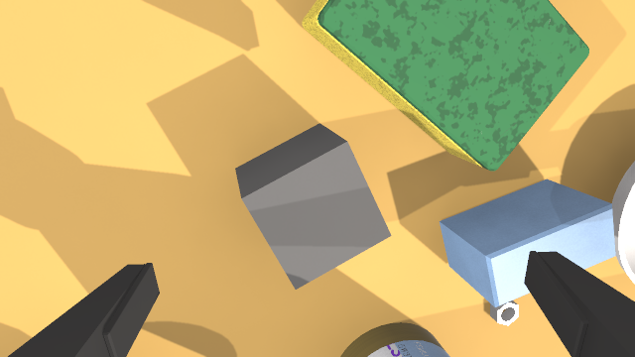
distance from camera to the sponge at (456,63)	161 millimetres
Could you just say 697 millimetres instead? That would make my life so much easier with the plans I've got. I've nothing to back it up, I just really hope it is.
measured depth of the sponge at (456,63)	161 millimetres
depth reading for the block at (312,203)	155 millimetres
